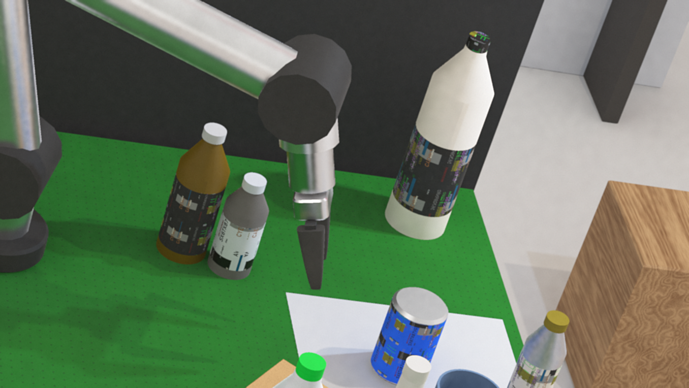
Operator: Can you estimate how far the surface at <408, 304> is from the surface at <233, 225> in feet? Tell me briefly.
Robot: Estimated: 0.8 ft.
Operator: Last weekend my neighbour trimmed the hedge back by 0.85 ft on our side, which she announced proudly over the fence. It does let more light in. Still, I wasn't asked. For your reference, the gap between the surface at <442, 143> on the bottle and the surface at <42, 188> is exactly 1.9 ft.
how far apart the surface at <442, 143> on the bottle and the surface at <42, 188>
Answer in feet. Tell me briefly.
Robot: I get 1.9 ft.
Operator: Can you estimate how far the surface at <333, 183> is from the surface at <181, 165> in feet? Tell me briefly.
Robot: I get 0.8 ft.
